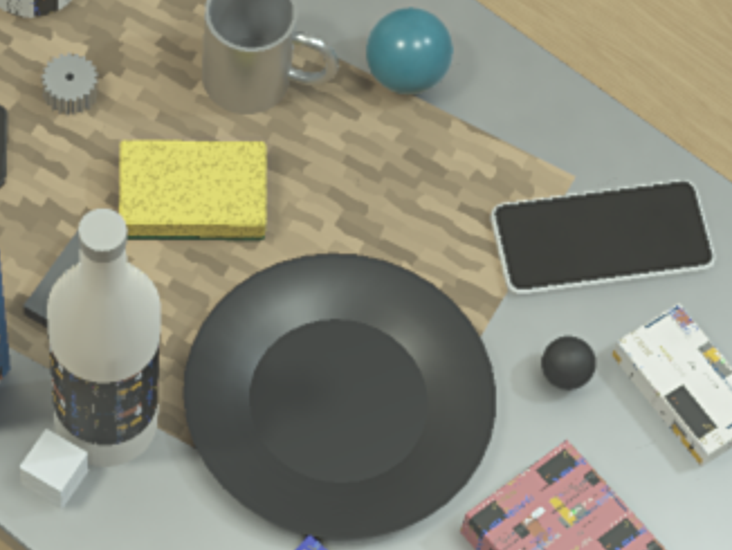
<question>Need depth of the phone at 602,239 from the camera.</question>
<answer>approximately 1.97 m</answer>
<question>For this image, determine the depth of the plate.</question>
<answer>approximately 1.93 m</answer>
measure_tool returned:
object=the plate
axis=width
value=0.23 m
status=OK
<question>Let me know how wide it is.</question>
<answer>0.23 m</answer>
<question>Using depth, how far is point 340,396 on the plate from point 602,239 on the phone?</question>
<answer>approximately 0.24 m</answer>
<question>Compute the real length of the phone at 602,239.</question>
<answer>approximately 0.16 m</answer>
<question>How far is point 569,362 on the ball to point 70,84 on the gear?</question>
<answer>approximately 0.44 m</answer>
